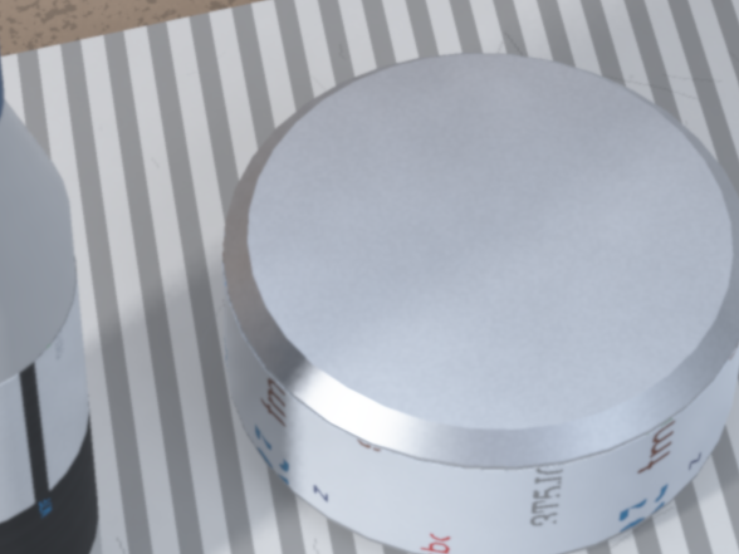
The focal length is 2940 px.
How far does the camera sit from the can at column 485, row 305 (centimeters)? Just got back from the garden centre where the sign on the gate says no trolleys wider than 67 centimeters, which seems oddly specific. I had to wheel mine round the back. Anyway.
Approx. 45.7 centimeters.

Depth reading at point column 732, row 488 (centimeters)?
Approx. 47.9 centimeters.

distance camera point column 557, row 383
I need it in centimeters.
Approx. 44.8 centimeters.

